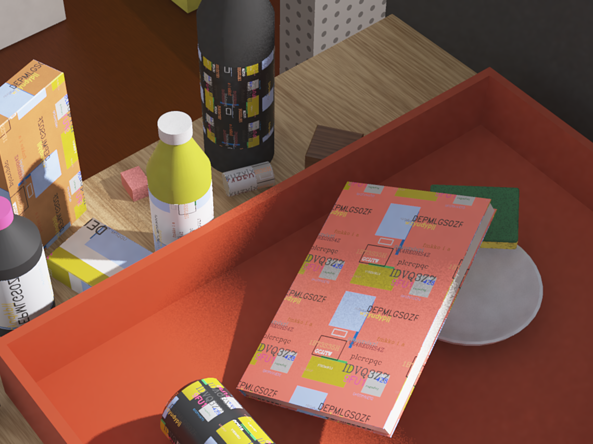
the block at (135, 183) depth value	122.7 cm
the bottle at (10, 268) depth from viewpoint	103.9 cm
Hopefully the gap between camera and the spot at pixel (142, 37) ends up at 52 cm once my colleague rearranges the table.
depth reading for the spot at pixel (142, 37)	265.9 cm
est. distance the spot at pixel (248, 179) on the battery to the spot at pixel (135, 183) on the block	11.7 cm
